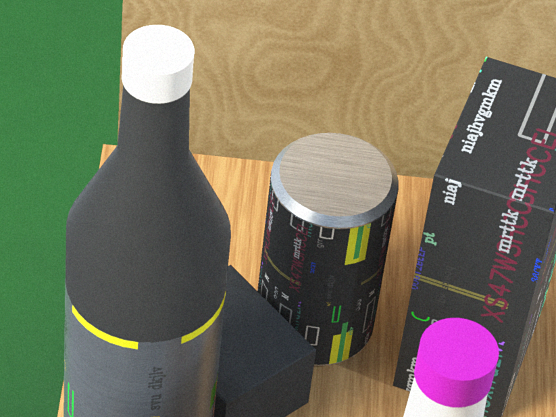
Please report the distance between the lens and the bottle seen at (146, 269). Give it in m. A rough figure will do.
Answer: About 0.99 metres
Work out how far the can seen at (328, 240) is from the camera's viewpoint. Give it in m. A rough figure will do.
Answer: About 1.13 metres
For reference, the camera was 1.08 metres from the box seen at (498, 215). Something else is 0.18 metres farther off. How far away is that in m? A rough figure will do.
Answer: 1.26 metres
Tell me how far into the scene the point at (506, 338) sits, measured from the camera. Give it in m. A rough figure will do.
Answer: About 1.14 metres
